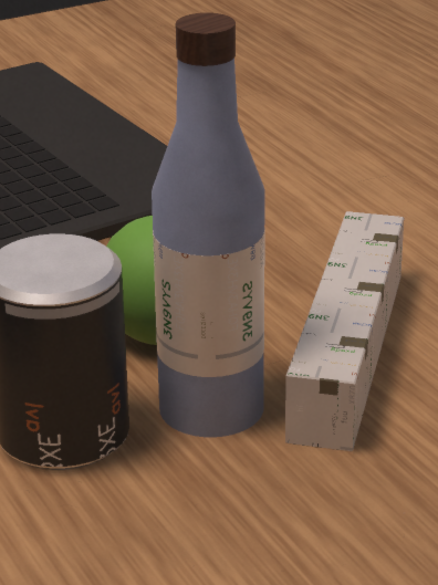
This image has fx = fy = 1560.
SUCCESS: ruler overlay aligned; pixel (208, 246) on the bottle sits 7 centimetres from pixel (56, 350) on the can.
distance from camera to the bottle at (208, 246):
60 centimetres
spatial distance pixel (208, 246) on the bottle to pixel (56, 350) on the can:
7 centimetres
